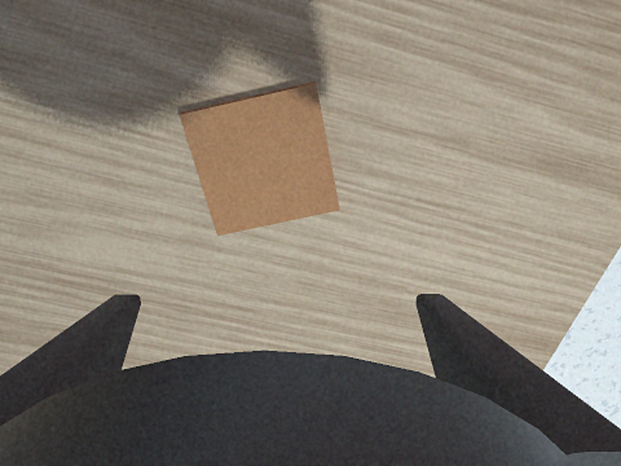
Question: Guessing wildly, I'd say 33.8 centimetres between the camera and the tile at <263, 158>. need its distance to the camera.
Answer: About 18 centimetres

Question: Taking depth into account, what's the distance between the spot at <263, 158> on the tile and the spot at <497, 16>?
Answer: About 8.8 centimetres

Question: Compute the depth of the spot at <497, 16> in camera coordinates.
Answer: About 16.8 centimetres

